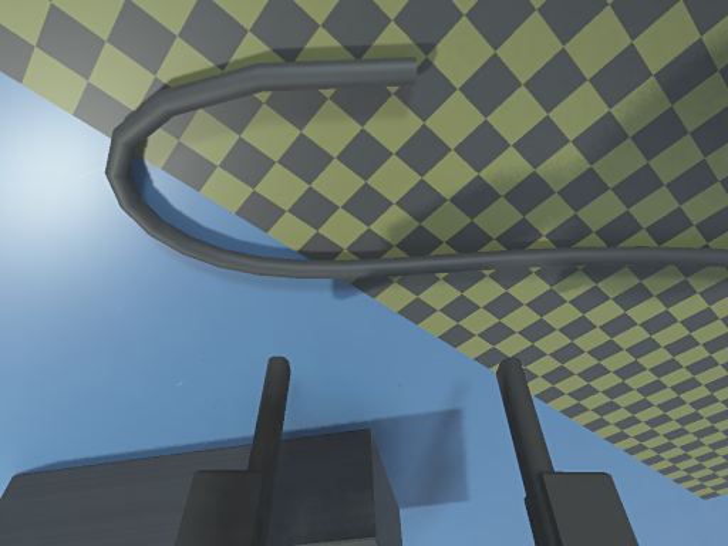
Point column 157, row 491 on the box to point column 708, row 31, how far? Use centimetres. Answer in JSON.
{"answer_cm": 25.9}
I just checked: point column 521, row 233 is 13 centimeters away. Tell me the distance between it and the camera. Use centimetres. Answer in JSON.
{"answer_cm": 13}
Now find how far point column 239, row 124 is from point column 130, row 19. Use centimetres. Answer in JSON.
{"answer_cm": 2.9}
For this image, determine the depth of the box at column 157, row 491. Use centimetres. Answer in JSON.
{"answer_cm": 20.2}
